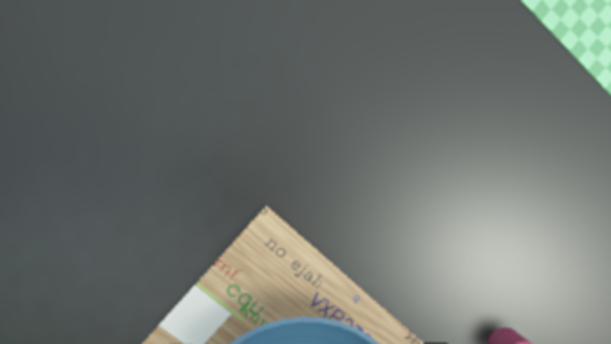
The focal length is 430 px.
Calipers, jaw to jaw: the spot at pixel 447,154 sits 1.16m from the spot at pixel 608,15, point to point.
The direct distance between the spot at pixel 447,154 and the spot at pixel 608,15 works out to 1.16m.
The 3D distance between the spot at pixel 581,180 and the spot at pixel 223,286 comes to 0.24m.
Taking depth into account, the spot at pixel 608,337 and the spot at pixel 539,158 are 0.14m apart.
